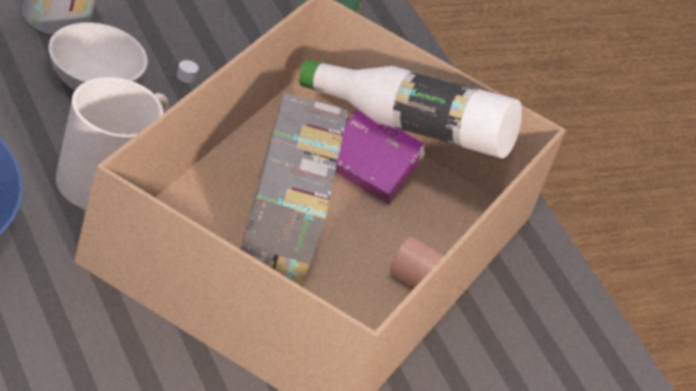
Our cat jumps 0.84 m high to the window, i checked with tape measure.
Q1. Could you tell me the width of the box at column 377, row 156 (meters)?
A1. Around 0.08 m, I'd say.

